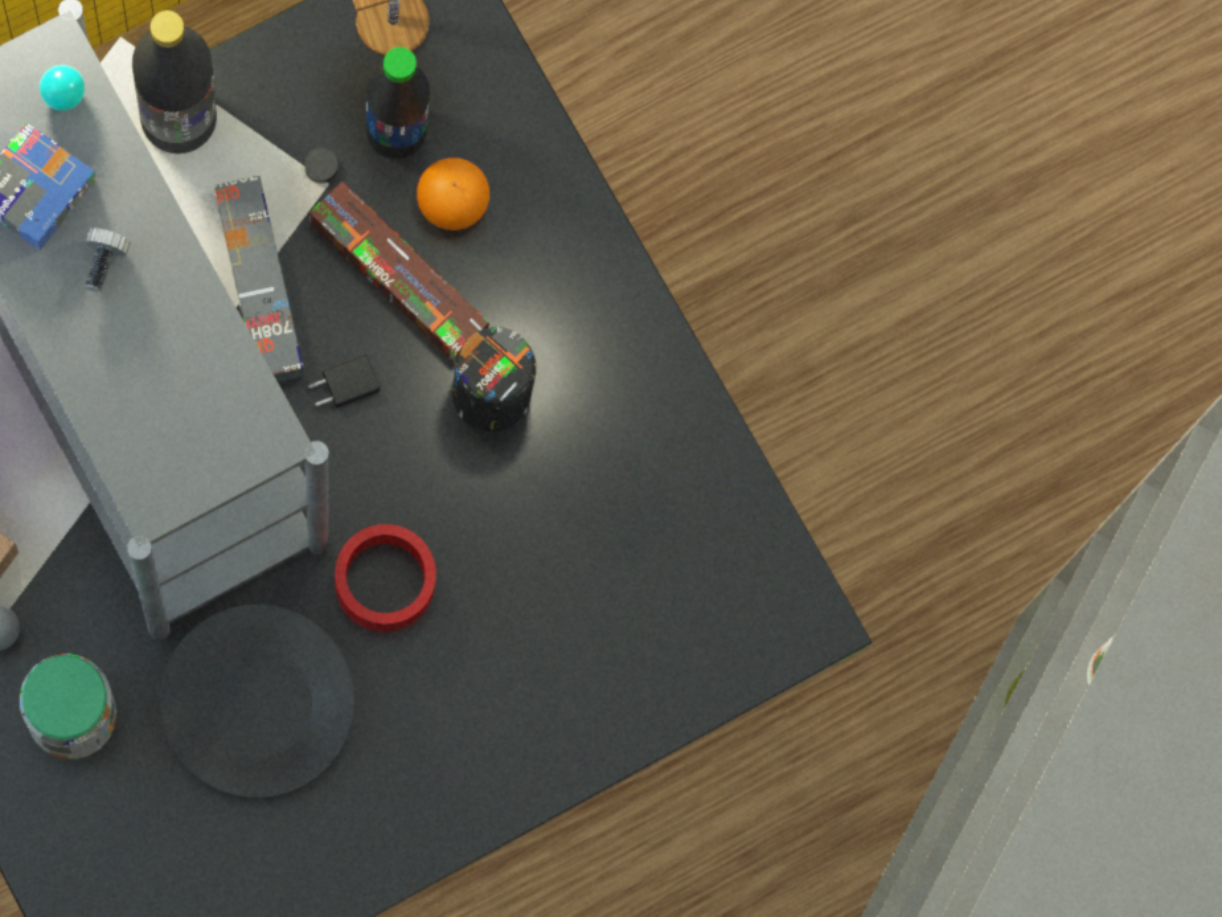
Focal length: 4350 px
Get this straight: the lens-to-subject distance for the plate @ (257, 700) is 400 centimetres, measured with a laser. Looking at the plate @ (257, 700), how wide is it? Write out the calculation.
Depth ~ 400.0 cm (as stated)
Endpoints: (160, 701), (353, 701)
Size in pixels = 353 - 160 = 193 px
Real size = depth * size in pixels / focal length = 400.0 * 193 / 4350 = 17.7 cm
